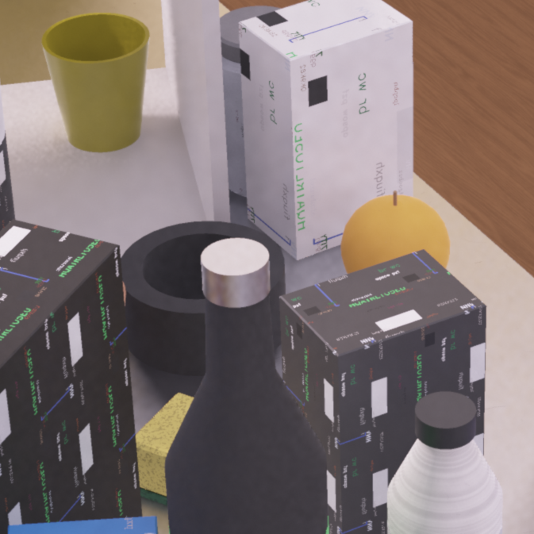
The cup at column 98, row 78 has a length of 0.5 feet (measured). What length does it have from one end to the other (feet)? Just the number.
0.5
